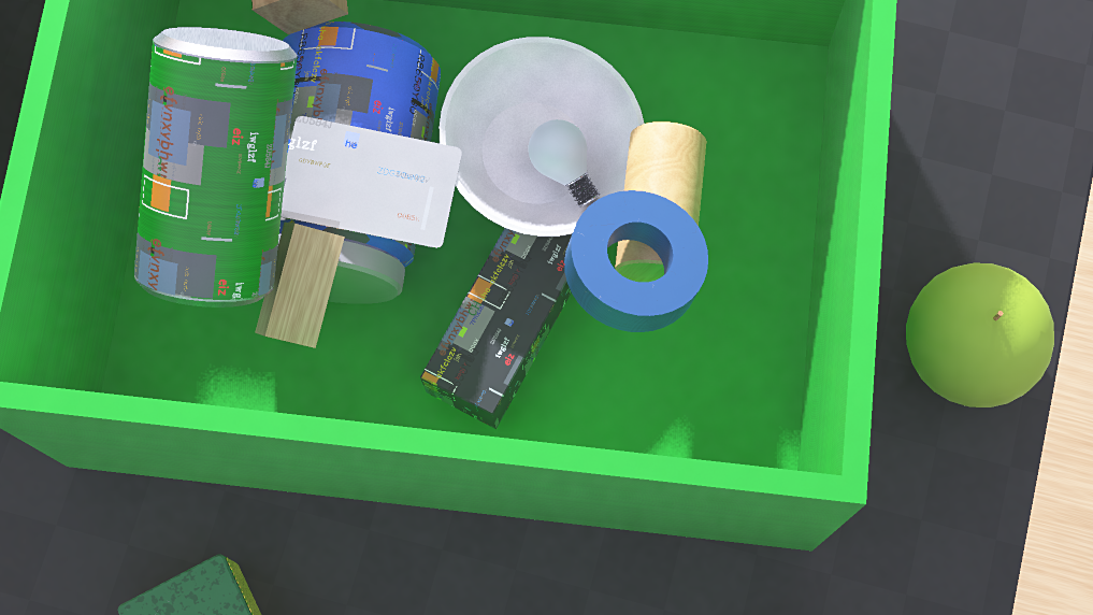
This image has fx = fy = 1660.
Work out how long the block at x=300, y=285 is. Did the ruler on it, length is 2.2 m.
Roughly 2.2 in. The 2.2 m figure must have the wrong number or unit.

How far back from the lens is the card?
33.2 in from the camera.

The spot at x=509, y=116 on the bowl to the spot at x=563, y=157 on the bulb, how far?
Close to 2.1 in.

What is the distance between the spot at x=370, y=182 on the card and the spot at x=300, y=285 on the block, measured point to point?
About 2.6 in apart.

